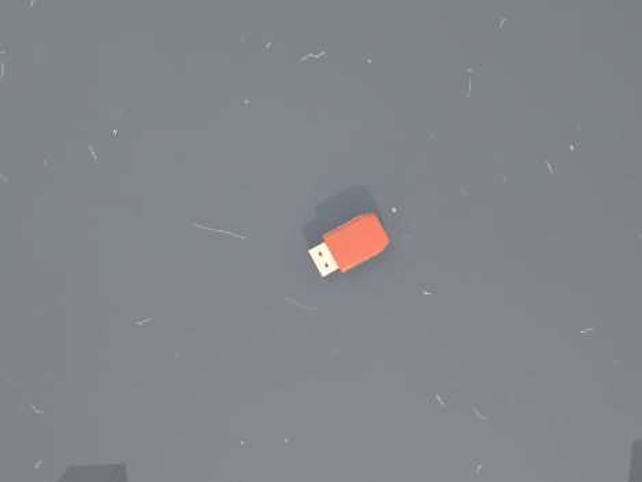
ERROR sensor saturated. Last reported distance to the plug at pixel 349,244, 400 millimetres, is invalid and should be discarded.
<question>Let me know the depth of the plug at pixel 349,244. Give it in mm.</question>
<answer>304 millimeters</answer>
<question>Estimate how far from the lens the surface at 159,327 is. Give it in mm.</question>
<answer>311 millimeters</answer>
